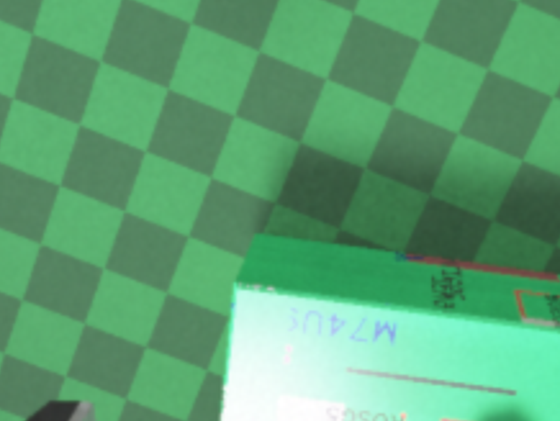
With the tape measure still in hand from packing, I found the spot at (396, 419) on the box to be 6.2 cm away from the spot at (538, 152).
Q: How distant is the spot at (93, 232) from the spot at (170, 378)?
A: about 3.9 cm
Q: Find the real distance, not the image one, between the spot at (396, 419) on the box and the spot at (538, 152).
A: 6.2 cm
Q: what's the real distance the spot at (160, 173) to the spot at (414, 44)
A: about 6.1 cm
